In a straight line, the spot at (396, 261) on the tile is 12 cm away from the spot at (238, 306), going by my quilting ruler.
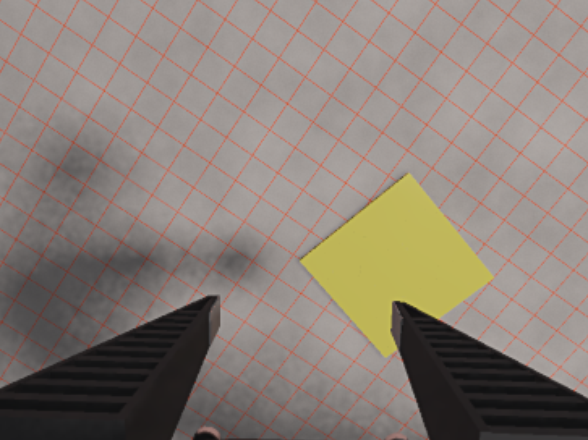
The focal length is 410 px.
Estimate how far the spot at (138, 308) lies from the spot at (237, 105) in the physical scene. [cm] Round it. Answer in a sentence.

The Euclidean distance from the spot at (237, 105) to the spot at (138, 308) measures 17 cm.

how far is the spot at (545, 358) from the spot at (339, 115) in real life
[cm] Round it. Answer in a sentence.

Going straight from the spot at (339, 115) to the spot at (545, 358) covers 24 cm.

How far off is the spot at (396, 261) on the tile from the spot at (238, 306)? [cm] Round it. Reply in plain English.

Straight-line distance, the spot at (396, 261) on the tile to the spot at (238, 306): 12 cm.

